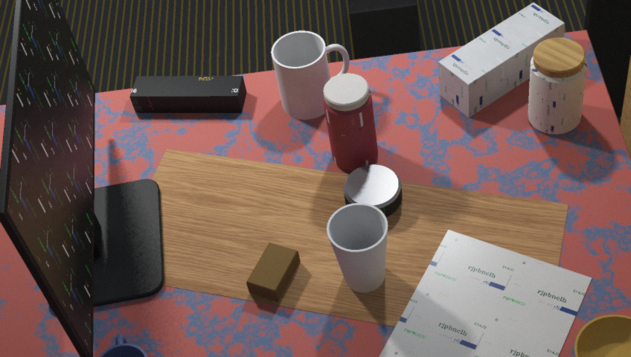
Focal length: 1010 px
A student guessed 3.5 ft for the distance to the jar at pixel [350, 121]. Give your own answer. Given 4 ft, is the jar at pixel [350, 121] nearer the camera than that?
nope
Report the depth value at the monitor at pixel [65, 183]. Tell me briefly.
The monitor at pixel [65, 183] sits about 4.3 ft away.
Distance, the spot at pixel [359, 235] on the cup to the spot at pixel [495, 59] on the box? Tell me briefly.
Just about 1.2 ft.
